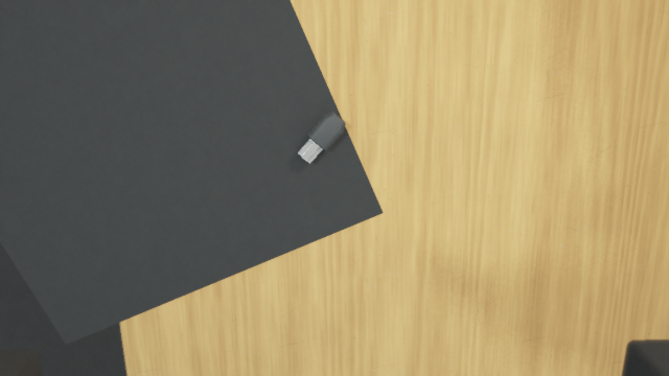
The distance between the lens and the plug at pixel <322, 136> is 0.386 metres.
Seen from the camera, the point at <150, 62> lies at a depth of 0.385 metres.
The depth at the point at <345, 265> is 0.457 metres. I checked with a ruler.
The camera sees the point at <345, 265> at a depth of 0.457 metres.
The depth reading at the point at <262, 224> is 0.446 metres.
